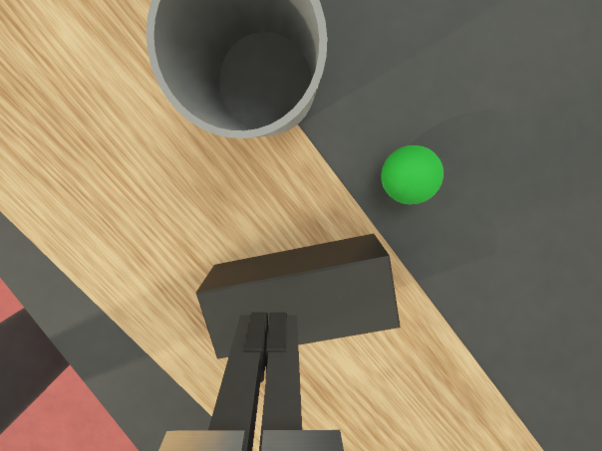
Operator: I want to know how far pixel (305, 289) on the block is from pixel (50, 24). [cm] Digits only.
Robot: 24.7
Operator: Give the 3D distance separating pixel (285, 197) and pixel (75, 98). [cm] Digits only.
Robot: 16.5
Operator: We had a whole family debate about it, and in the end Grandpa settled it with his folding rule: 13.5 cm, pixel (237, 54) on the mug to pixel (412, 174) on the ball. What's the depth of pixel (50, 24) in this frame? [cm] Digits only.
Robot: 21.1
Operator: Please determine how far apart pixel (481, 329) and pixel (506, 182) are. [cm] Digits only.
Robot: 11.9
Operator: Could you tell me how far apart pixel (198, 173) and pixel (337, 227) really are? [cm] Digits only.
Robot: 10.9
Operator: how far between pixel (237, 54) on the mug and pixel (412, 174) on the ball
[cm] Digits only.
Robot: 13.5
